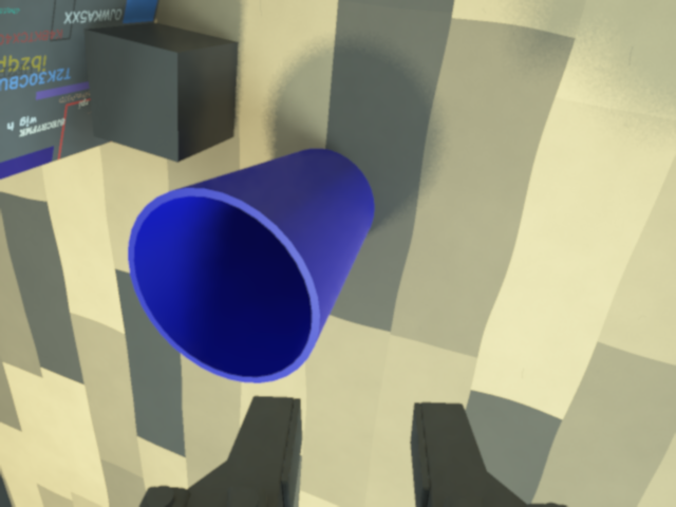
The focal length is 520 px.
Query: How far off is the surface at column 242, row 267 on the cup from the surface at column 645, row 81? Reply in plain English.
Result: I get 198 millimeters.
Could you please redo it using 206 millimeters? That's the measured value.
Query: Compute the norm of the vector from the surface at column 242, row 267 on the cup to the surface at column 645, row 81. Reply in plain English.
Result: 206 millimeters
